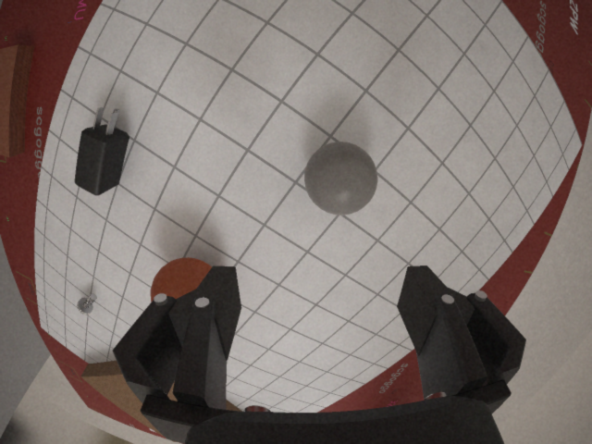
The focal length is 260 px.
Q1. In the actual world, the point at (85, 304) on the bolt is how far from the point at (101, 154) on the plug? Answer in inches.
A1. 7.1

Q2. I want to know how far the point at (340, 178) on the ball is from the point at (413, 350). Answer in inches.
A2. 9.2

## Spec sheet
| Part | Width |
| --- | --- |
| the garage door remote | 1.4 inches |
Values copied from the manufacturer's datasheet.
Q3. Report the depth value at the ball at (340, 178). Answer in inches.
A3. 5.1

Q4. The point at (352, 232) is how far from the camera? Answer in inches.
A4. 7.4

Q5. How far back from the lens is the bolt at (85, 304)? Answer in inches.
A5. 8.1

